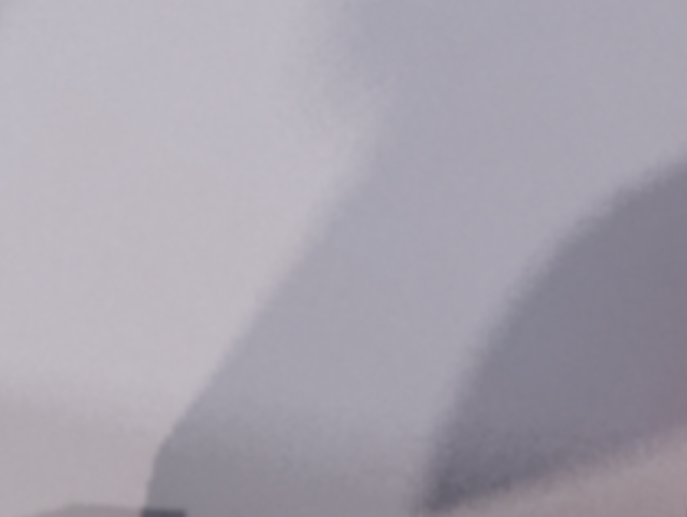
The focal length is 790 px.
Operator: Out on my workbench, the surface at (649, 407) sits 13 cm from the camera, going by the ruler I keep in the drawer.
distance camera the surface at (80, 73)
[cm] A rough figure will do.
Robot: 12 cm
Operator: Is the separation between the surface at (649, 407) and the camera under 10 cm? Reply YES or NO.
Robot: NO
